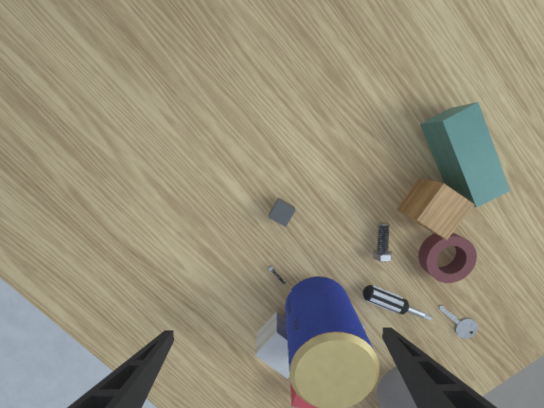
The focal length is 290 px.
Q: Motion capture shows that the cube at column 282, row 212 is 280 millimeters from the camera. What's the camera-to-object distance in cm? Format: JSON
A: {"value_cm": 28}
